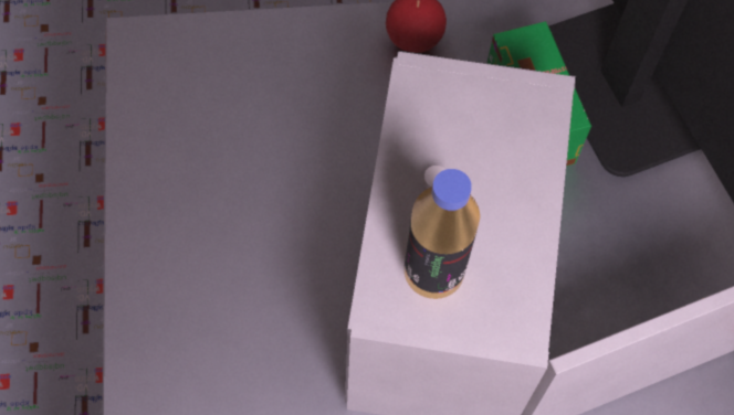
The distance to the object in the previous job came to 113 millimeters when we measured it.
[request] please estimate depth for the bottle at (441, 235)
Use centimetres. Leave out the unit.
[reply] 95.3
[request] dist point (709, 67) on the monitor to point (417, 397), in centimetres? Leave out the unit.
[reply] 46.1
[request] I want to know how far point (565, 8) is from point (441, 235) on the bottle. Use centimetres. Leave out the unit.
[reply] 64.1
